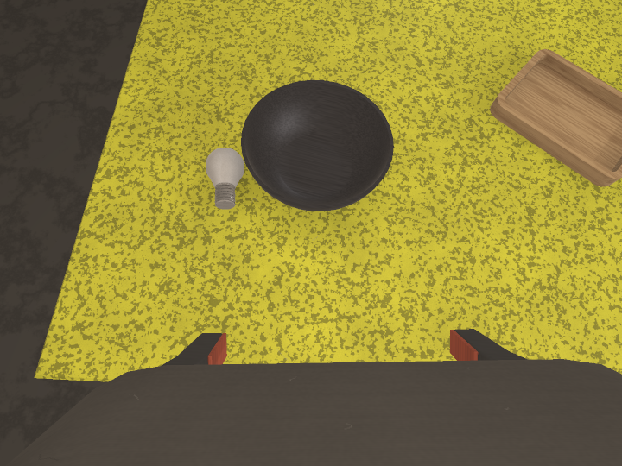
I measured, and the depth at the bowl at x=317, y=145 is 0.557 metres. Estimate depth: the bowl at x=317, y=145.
The depth is 0.557 metres.
